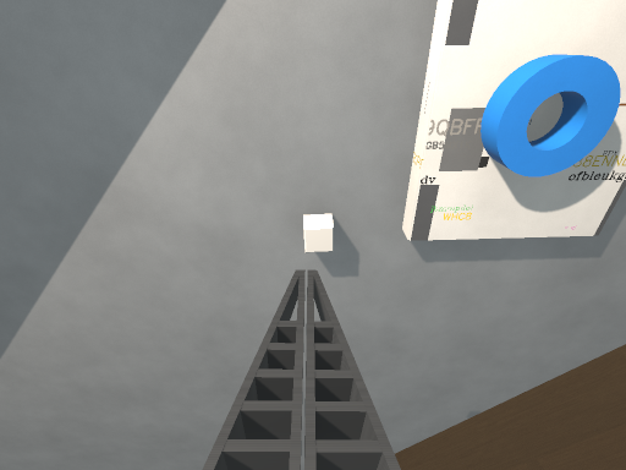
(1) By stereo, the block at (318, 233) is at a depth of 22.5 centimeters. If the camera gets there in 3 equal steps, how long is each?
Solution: 7.5 centimeters
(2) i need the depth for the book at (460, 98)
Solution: approximately 18.3 centimeters
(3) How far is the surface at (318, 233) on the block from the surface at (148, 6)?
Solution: approximately 16.6 centimeters
